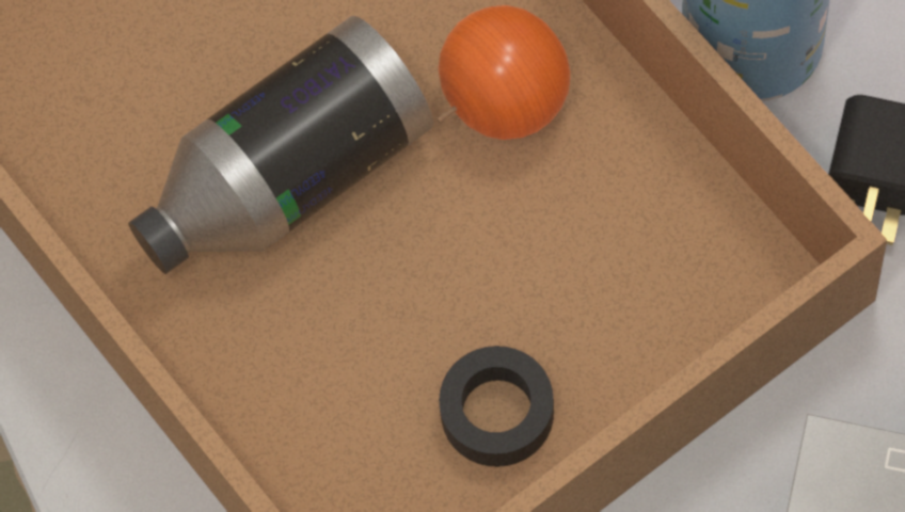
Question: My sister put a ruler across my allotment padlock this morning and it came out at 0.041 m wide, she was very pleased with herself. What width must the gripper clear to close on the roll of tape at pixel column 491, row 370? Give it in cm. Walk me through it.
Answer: Depth ≈ 160.1 cm
Opposite edges: (440, 406), (553, 406)
Size in the image = 553 − 440 = 113 px
Focal length ≈ 3490 px
Physical size = depth × size in the image / focal length = 160.1 × 113 / 3490 = 5.2 cm
